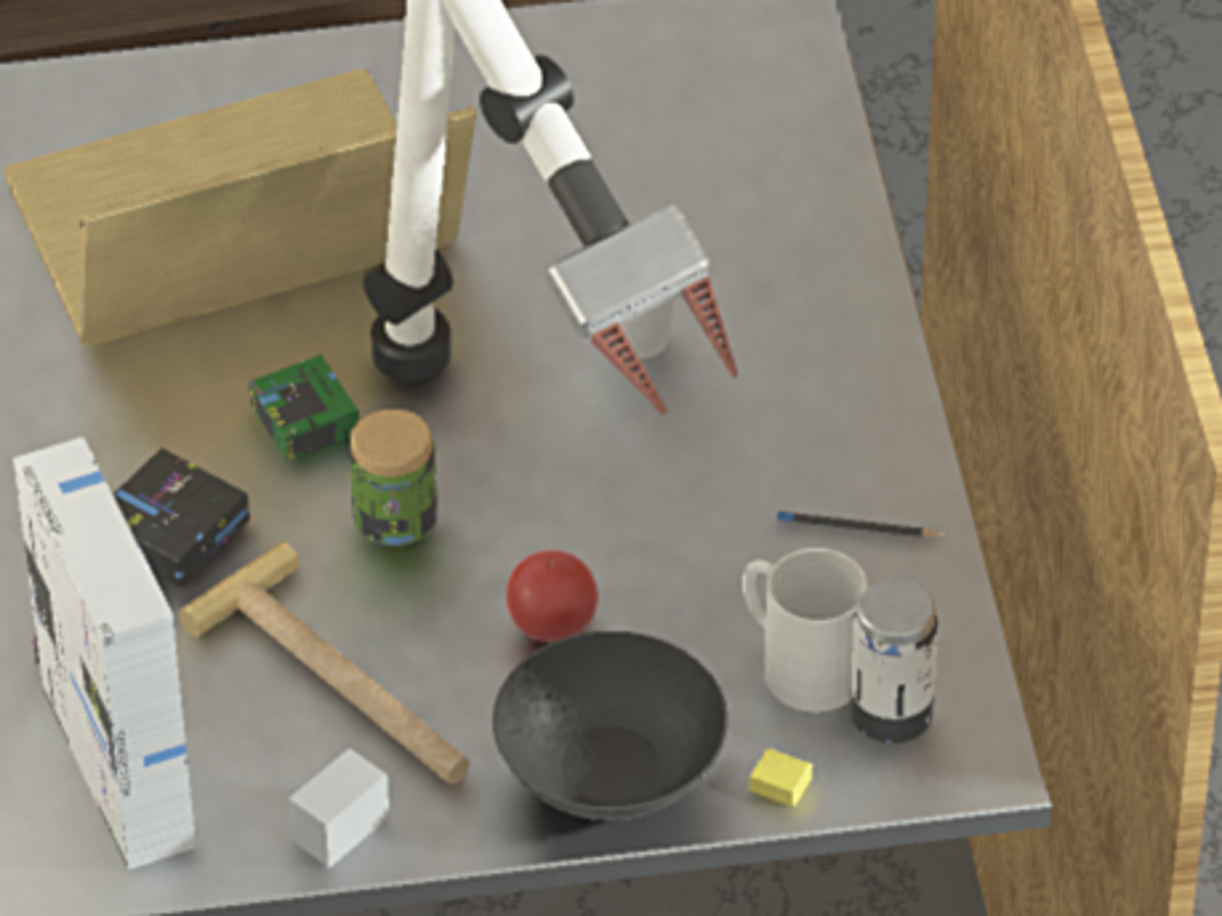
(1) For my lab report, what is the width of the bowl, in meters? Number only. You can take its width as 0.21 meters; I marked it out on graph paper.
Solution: 0.21
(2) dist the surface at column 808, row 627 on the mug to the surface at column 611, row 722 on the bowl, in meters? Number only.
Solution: 0.21
